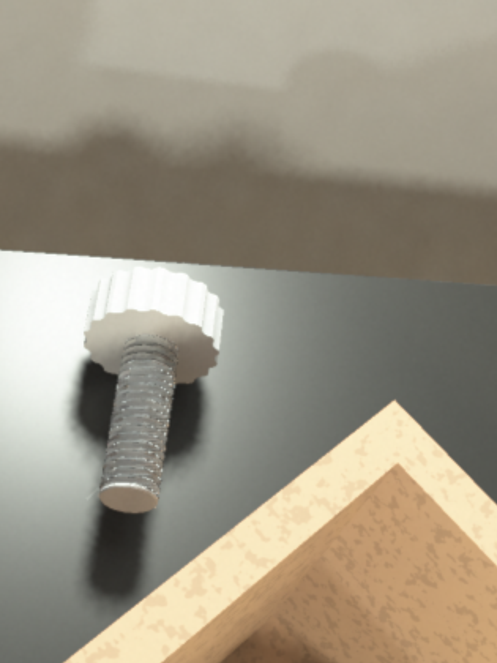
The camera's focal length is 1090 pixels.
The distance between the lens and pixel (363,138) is 67.6 centimeters.
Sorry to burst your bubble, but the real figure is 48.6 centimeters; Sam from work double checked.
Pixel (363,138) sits 48.6 centimeters from the camera.
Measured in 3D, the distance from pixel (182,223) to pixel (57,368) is 24 centimeters.
